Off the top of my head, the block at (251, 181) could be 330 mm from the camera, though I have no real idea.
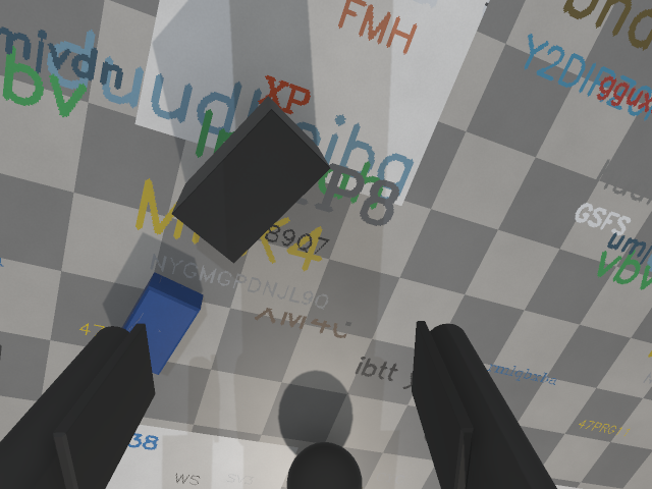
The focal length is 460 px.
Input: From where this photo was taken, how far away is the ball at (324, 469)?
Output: 248 mm
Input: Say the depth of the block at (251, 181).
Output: 168 mm
